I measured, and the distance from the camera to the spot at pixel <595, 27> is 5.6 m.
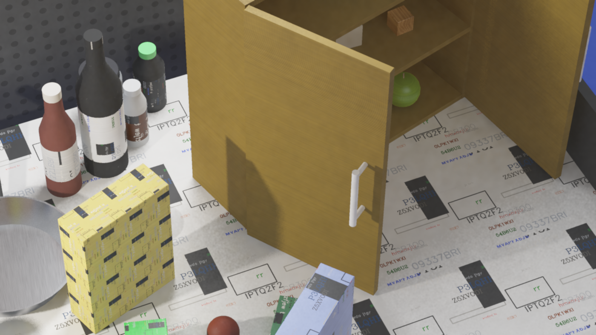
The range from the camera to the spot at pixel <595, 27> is 5.6 m.
